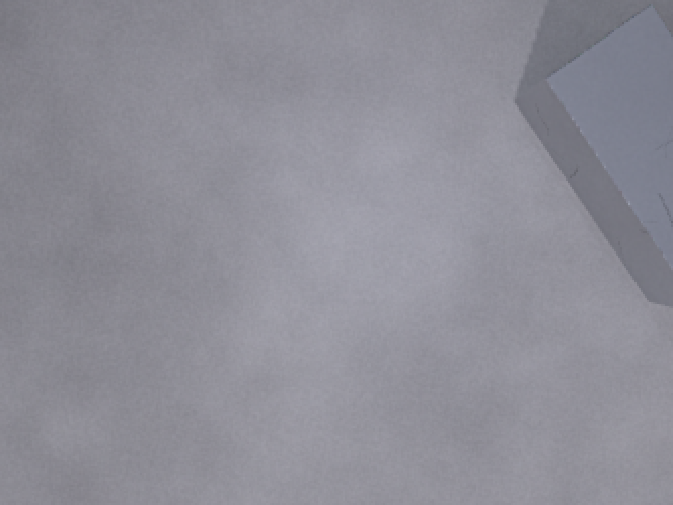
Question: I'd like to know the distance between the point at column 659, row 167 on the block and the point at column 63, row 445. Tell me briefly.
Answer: roughly 17.4 cm

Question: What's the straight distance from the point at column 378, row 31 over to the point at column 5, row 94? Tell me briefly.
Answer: Close to 10.1 cm.

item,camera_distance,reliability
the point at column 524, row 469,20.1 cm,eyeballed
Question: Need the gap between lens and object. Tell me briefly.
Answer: About 21.8 cm from the camera.

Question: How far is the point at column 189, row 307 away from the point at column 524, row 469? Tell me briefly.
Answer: I get 10.6 cm.

